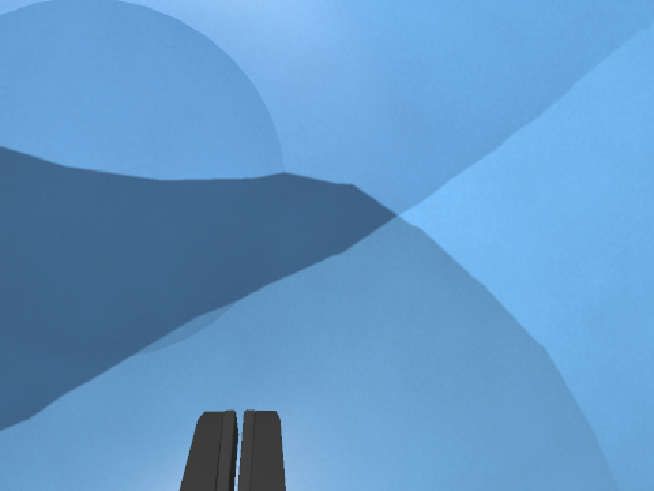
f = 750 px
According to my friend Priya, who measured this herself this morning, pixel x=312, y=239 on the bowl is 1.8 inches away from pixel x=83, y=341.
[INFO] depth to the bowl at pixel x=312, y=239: 5.4 inches.
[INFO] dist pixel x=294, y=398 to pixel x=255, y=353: 0.4 inches.
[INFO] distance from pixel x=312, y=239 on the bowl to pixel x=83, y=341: 1.8 inches.
